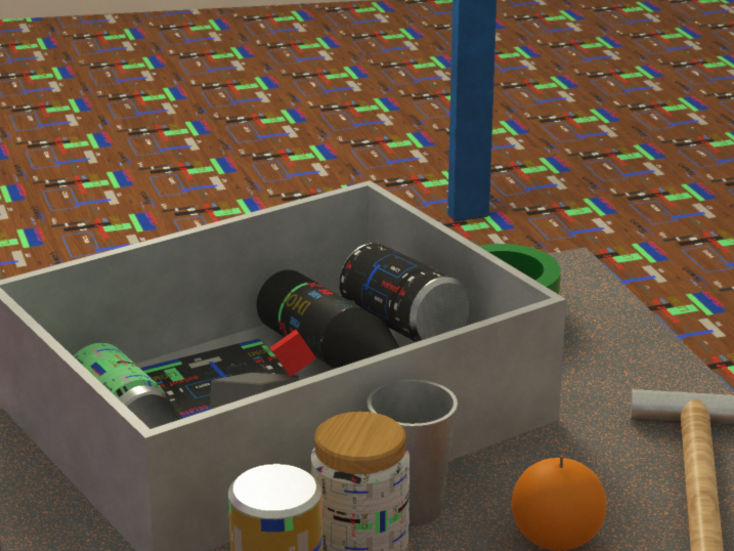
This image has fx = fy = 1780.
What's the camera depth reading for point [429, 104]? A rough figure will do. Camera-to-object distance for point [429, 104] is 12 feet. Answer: 12 feet
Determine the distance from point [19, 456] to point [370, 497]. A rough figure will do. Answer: 1 foot
